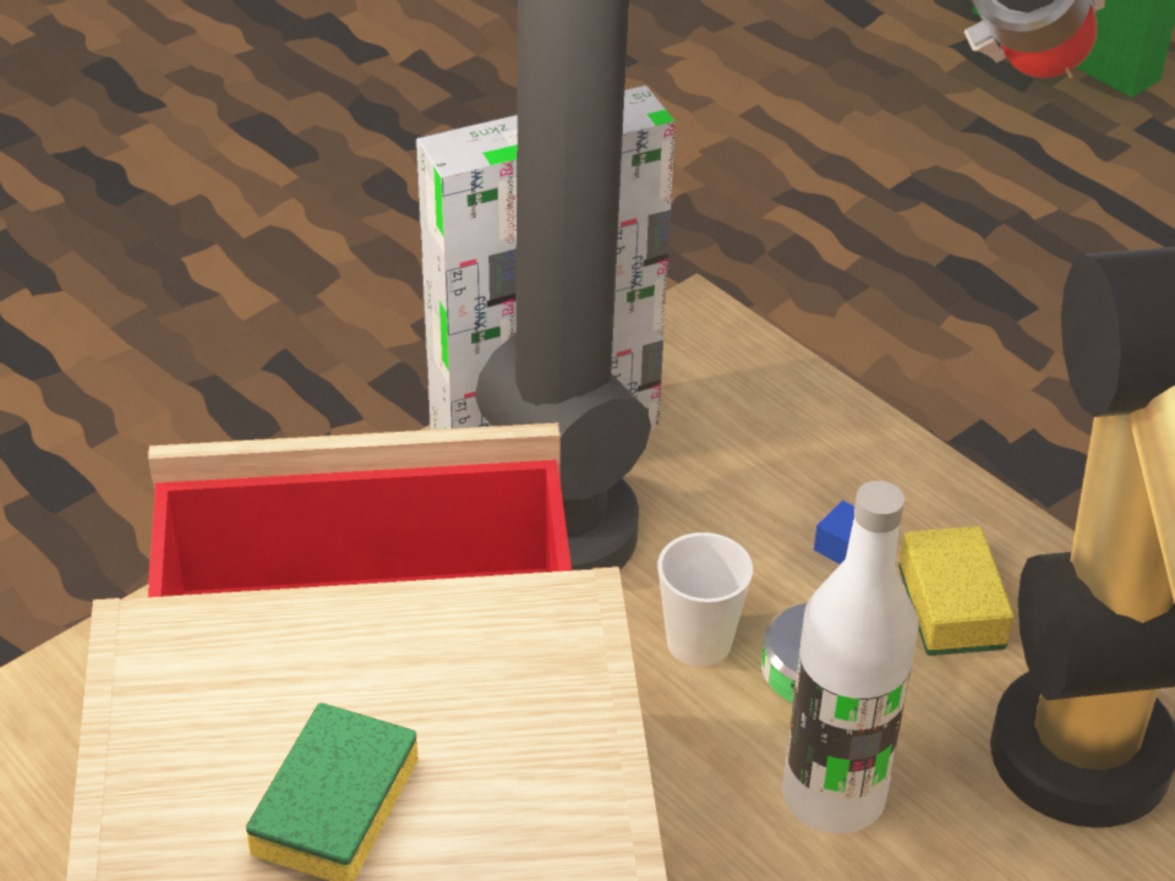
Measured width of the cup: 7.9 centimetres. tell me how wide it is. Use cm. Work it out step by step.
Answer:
Physical size = 7.9 cm (from the question)
So the width is 7.9 cm.
